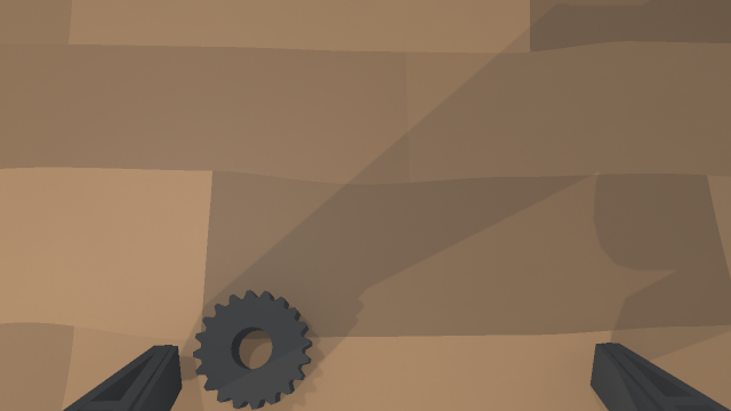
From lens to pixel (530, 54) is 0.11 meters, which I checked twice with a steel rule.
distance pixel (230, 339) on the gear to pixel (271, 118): 0.04 meters
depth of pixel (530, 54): 0.11 meters
